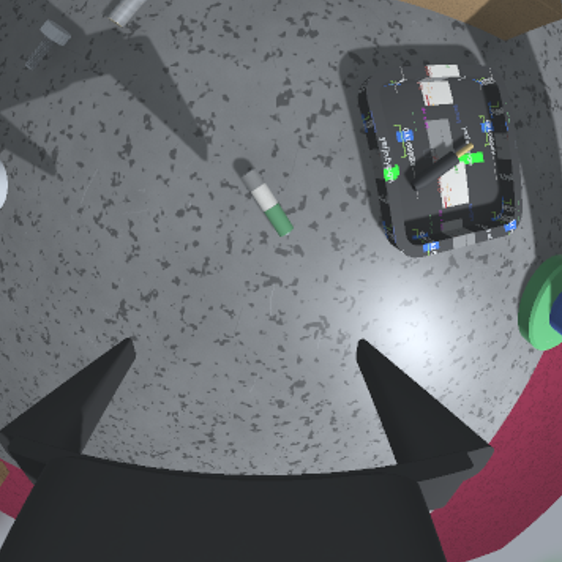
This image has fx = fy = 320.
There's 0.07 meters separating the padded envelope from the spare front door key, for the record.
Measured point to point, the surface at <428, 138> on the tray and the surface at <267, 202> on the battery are 0.11 meters apart.
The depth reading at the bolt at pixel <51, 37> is 0.12 meters.
